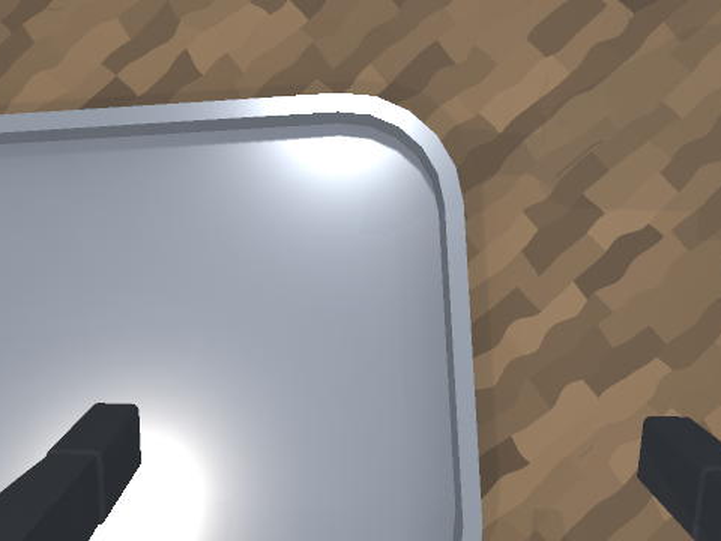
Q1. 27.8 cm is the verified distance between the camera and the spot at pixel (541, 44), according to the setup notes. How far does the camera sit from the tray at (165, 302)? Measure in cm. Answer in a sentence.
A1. It's 26.8 cm away.

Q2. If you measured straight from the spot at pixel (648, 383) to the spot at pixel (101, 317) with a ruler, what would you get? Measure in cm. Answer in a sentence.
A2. I get 23.9 cm.

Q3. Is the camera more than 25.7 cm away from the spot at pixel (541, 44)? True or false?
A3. True.

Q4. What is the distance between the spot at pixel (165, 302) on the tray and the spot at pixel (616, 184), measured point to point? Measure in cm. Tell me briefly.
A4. Straight line: 20.3 cm.

